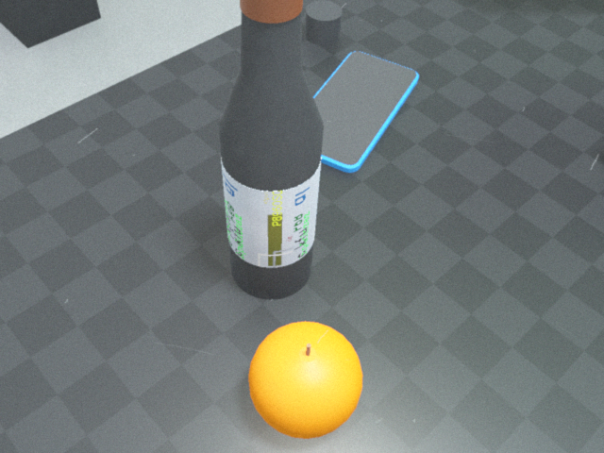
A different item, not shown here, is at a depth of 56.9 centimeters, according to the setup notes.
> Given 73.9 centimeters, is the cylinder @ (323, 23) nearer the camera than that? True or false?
True.
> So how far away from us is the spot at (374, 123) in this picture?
55.6 centimeters.
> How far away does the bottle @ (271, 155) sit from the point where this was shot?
33.6 centimeters.
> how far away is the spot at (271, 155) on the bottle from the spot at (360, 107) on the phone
25.3 centimeters.
